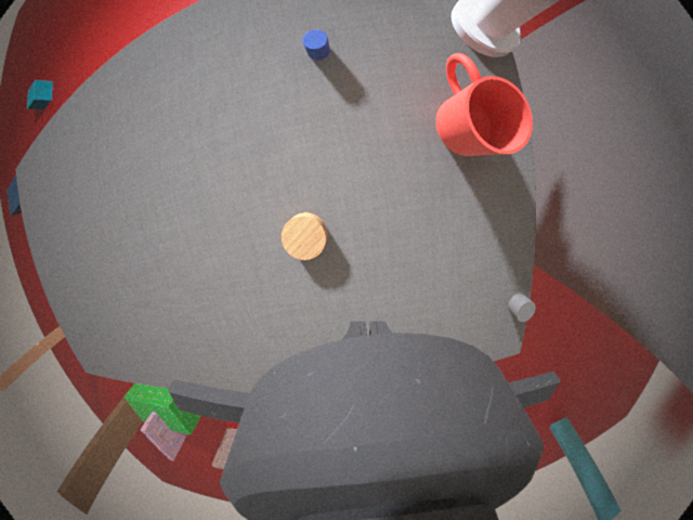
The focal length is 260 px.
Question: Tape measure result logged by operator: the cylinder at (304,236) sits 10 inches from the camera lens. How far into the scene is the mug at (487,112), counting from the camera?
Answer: Roughly 8 inches.

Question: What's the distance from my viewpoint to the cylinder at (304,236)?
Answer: 10 inches.

